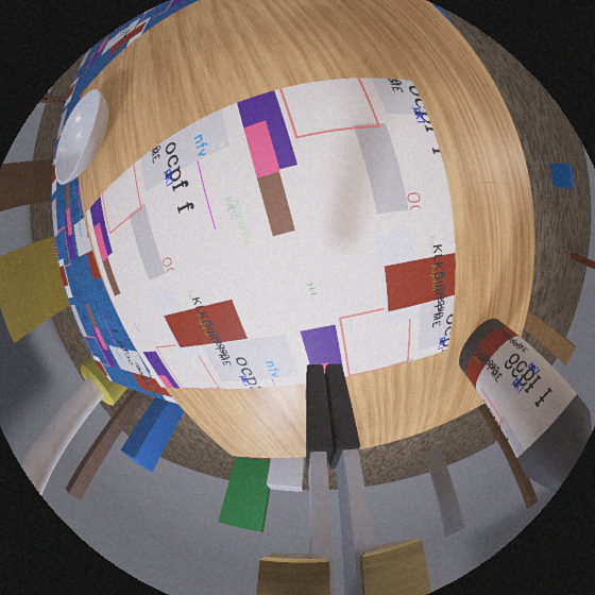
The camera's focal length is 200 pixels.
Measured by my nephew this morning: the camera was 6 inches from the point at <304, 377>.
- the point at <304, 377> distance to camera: 6 inches
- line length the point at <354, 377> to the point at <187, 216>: 6.7 inches
